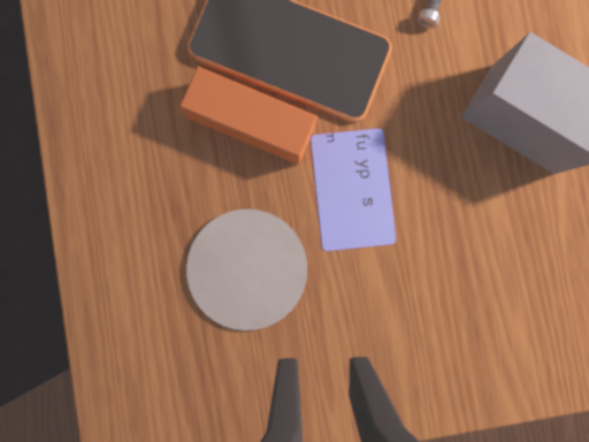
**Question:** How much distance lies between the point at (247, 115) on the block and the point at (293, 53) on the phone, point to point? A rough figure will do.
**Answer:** 6 cm.

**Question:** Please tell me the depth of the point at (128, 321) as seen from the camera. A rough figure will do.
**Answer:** 33 cm.

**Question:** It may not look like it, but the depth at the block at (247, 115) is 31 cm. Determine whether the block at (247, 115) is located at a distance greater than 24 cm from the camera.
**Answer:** Yes.

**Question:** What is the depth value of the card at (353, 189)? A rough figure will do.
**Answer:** 34 cm.

